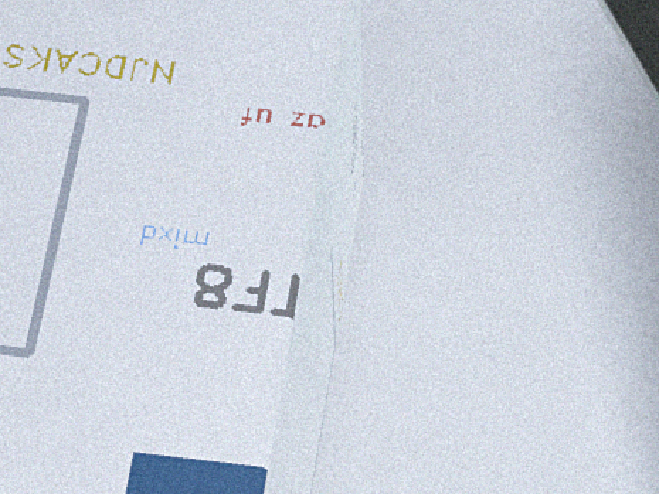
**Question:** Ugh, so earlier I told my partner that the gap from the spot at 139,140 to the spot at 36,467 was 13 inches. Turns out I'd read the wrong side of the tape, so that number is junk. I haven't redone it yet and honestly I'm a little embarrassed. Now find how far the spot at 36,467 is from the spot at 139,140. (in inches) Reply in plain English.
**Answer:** Straight-line distance, the spot at 139,140 to the spot at 36,467: 2.3 inches.

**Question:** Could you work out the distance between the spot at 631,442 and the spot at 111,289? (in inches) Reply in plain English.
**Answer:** From the spot at 631,442 to the spot at 111,289 it is 4.3 inches.

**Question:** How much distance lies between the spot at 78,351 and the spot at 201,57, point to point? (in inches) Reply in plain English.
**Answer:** The Euclidean distance from the spot at 78,351 to the spot at 201,57 measures 2.2 inches.

